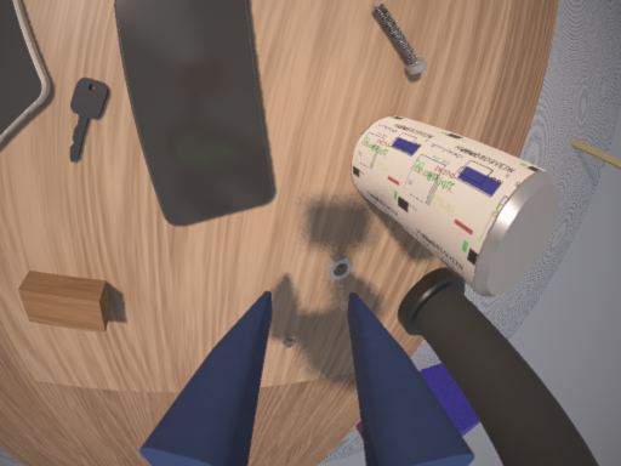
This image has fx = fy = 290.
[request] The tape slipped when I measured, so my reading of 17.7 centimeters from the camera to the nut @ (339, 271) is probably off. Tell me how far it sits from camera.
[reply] Approx. 23.5 centimeters
